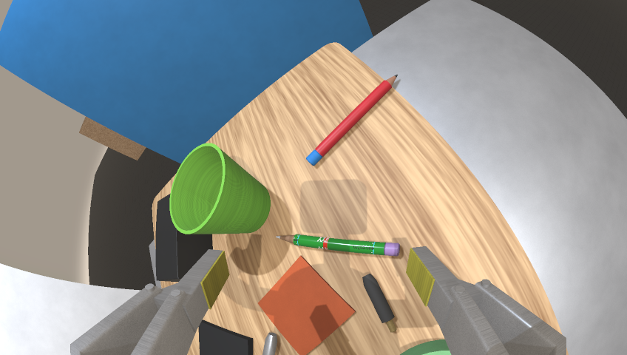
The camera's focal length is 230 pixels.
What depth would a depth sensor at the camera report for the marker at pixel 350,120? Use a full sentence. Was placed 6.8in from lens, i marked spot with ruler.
The marker at pixel 350,120 has a depth from the camera of 6.8in.

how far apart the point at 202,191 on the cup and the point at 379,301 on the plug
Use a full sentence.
The point at 202,191 on the cup and the point at 379,301 on the plug are 6.3in apart.

